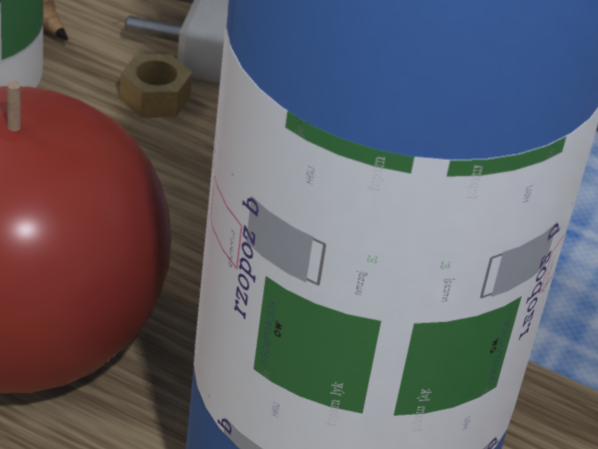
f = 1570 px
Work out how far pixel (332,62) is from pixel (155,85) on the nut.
They're about 19 centimetres apart.
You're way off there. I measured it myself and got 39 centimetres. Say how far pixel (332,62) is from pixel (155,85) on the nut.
Straight line: 39 centimetres.
